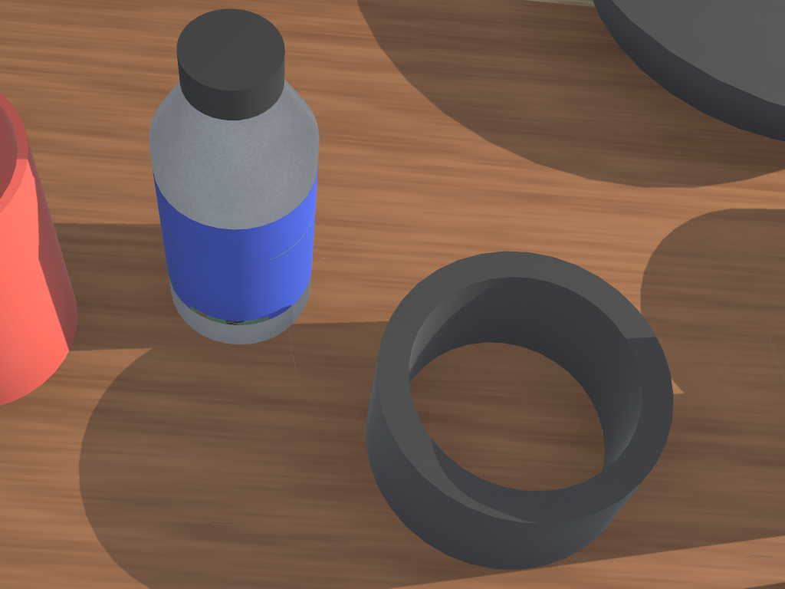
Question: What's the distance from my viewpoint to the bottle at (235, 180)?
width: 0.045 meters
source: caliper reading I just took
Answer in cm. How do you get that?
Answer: True size ~ 4.5 cm (your figure)
Edge pixels: (154, 187), (317, 165)
Apparent size = sqrt((317 - 154)**2 + (187 - 165)**2) = 164 px
Focal length ~ 1140 px
Distance = focal length * true size / apparent size = 1140 * 4.5 / 164 = 31.3 cm
